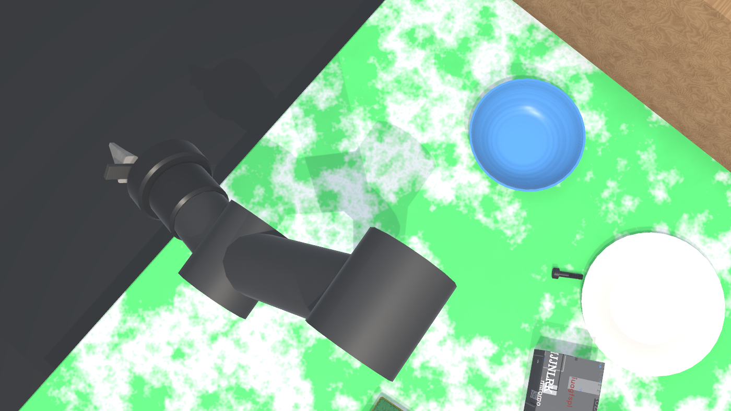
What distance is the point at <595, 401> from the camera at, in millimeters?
About 1029 millimetres from the camera.
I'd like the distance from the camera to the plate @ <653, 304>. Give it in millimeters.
I'd say 1116 millimetres.
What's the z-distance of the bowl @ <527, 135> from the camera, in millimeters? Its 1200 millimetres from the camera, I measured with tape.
I'll go with the given 1200 millimetres.
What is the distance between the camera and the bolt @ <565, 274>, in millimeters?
The camera is 1161 millimetres from the bolt @ <565, 274>.
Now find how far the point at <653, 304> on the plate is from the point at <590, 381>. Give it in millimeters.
169 millimetres
